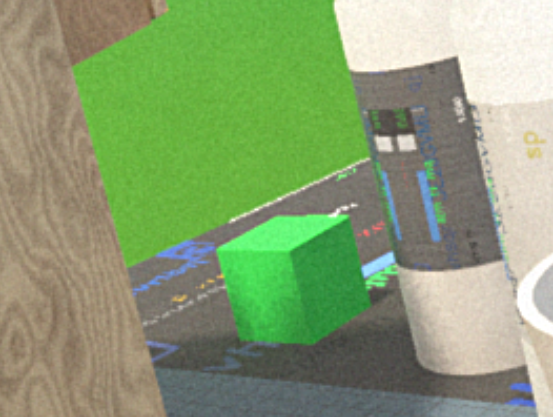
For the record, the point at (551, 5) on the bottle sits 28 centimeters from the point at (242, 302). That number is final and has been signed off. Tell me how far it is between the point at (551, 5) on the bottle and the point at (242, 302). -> 28 centimeters
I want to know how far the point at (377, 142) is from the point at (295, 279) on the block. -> 10 centimeters
